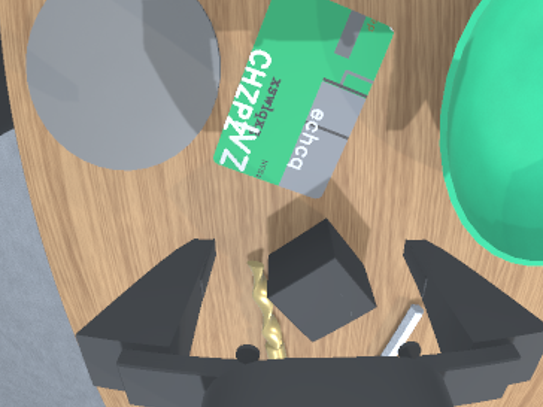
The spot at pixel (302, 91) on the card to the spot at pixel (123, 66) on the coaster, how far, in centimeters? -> roughly 7.9 centimeters
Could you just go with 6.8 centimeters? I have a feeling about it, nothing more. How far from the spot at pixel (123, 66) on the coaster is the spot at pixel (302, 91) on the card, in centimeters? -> roughly 7.9 centimeters
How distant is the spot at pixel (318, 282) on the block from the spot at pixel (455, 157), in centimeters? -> roughly 7.9 centimeters
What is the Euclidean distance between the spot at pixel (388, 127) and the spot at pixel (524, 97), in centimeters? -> roughly 7.1 centimeters
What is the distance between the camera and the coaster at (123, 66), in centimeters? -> roughly 16.7 centimeters
